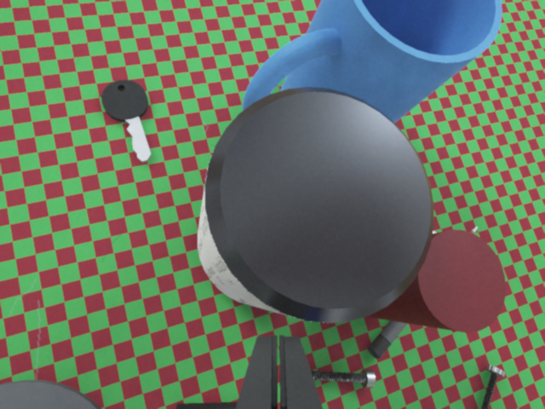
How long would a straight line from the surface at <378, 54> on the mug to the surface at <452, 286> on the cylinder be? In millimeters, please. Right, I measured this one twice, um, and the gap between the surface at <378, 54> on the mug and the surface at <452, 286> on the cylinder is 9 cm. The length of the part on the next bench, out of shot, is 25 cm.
90 mm
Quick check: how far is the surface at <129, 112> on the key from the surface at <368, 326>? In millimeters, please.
182 mm
